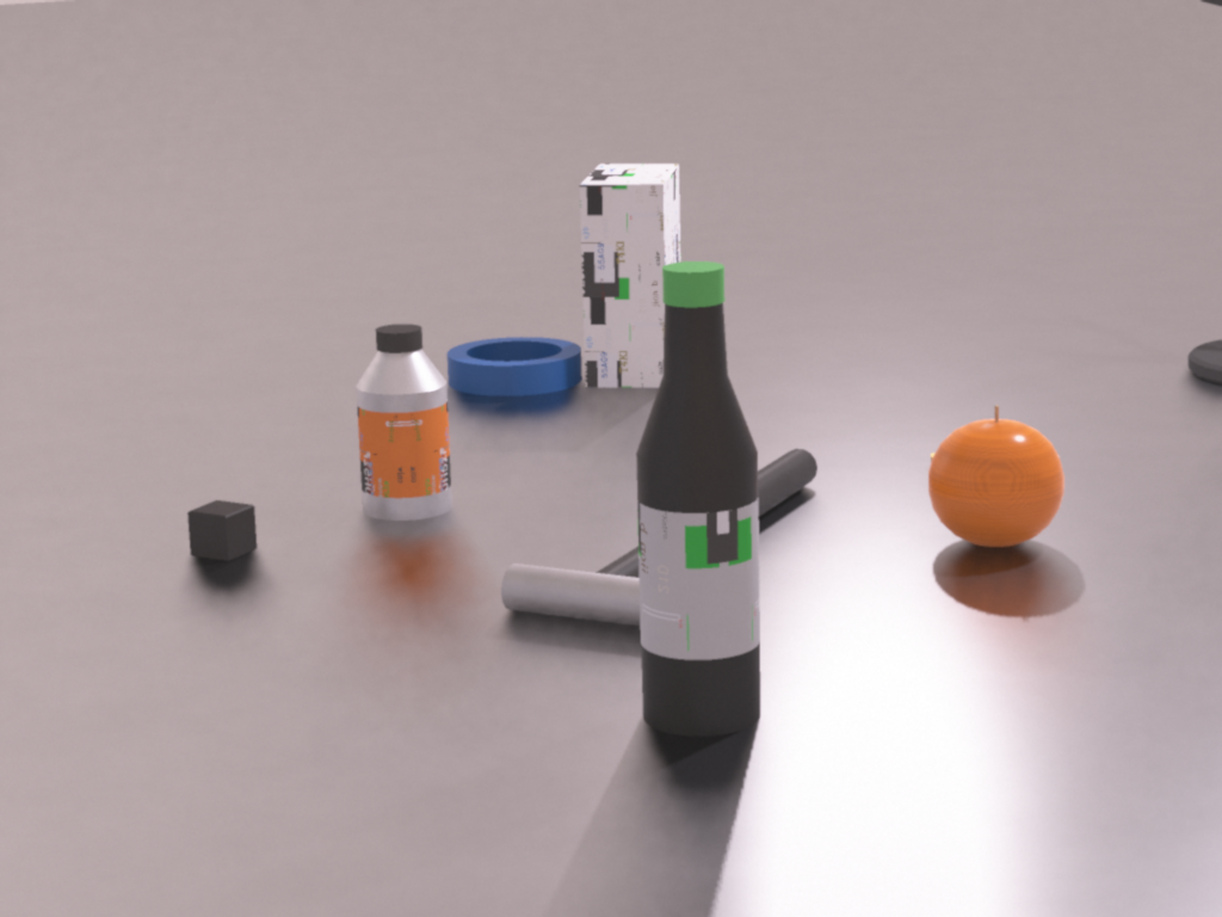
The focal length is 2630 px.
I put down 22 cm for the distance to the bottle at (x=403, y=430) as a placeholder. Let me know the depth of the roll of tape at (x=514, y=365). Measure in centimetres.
The camera is 203 cm from the roll of tape at (x=514, y=365).
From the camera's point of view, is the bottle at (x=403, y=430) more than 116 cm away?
Yes
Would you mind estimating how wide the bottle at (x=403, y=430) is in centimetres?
About 6 cm across.
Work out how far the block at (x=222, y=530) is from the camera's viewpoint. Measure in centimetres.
It's 162 cm away.
